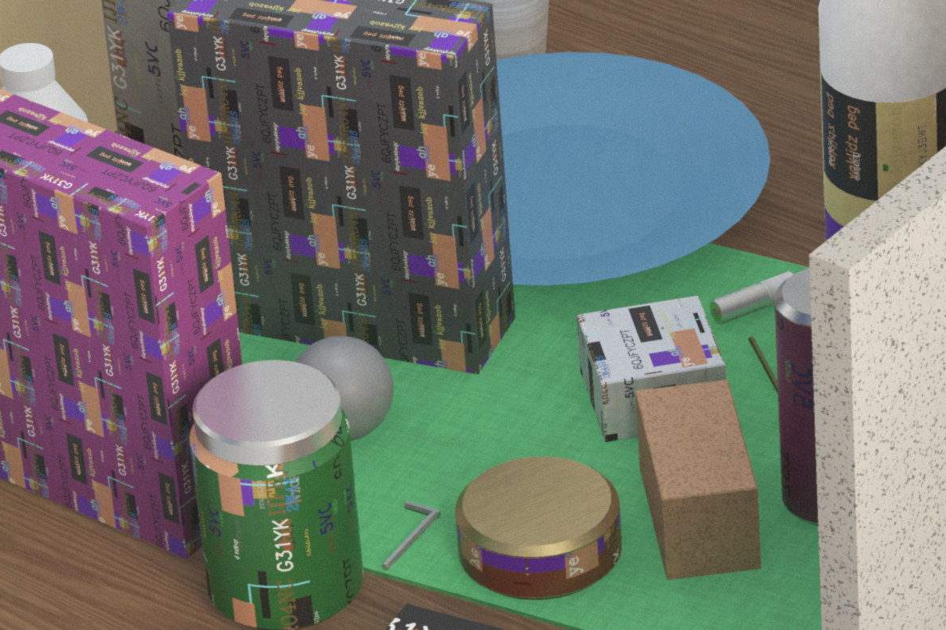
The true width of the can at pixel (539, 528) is 0.08 m.
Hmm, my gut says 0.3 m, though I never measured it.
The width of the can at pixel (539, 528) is 0.08 m.
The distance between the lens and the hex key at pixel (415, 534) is 2.69 m.
